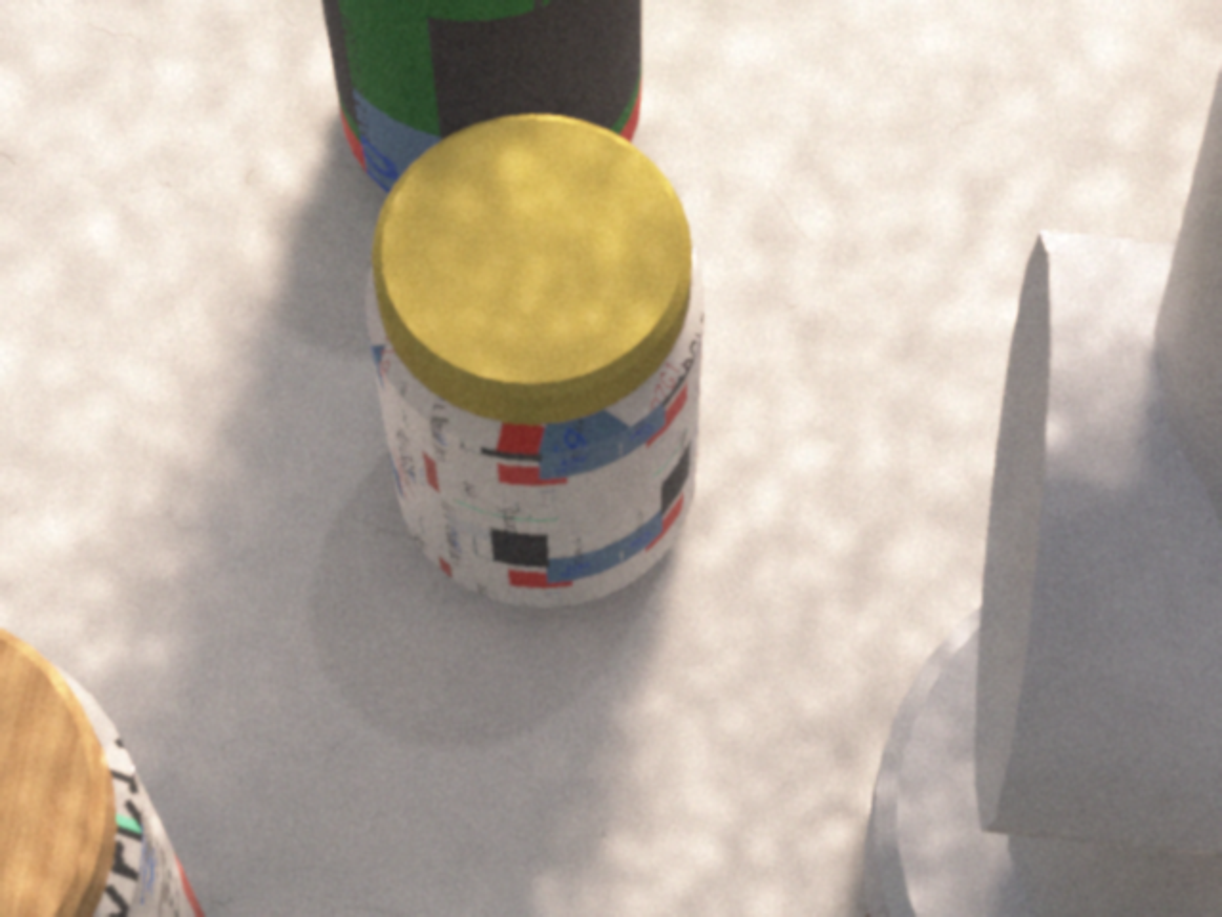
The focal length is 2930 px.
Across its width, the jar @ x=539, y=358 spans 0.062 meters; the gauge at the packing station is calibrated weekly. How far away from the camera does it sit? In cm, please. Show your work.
True span = 6.2 cm (your figure)
Endpoints: (373, 361), (701, 361)
Apparent span = 701 − 373 = 328 px
Distance from the camera = focal length × true span / apparent span = 2930 × 6.2 / 328 = 55.4 cm
